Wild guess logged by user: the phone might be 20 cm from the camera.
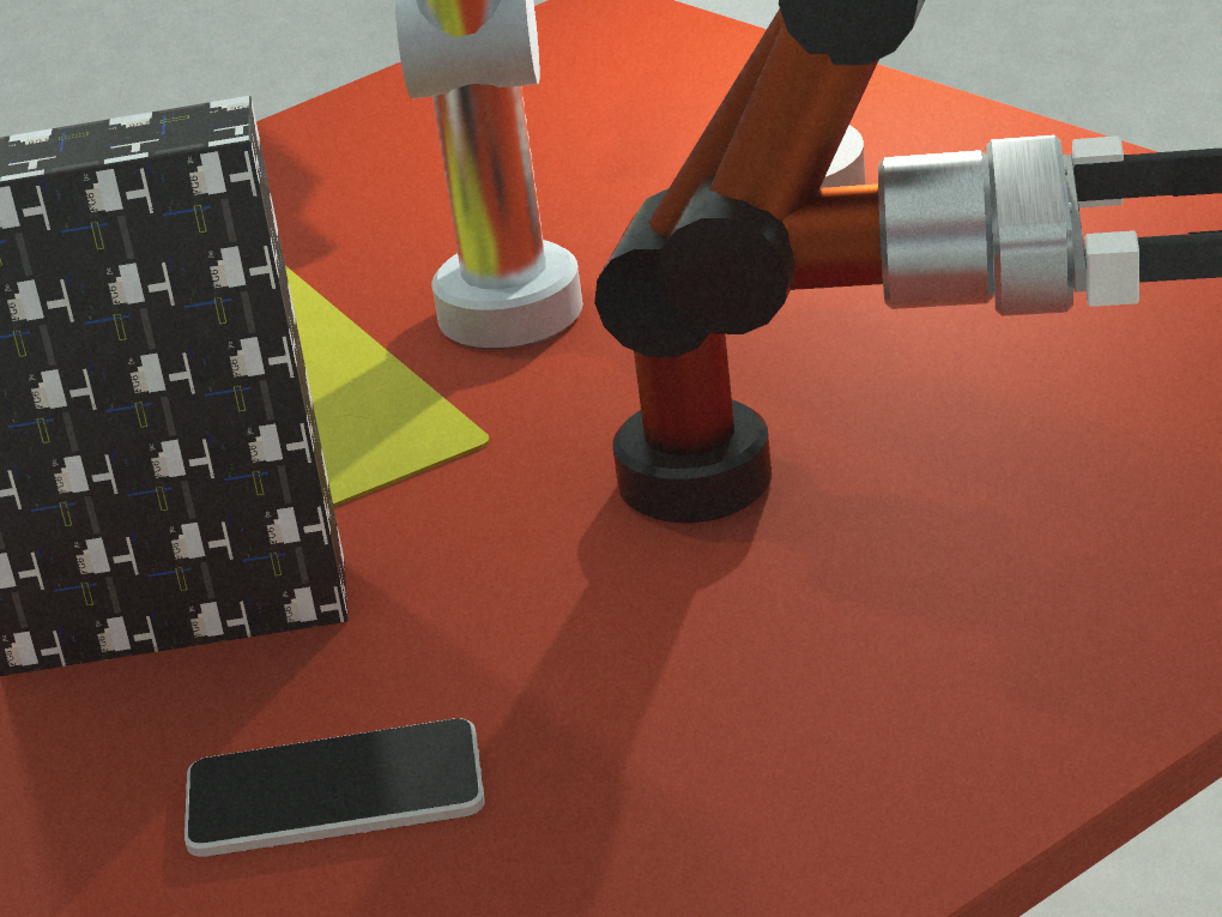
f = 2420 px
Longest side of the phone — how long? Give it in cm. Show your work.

Distance from the camera ≈ 116.0 cm
Edges: (186, 809), (480, 764)
Size in pixels = √((480 − 186)² + (809 − 764)²) = 297 px
Physical size = distance from the camera × size in pixels / focal length = 116.0 × 297 / 2420 = 14.2 cm
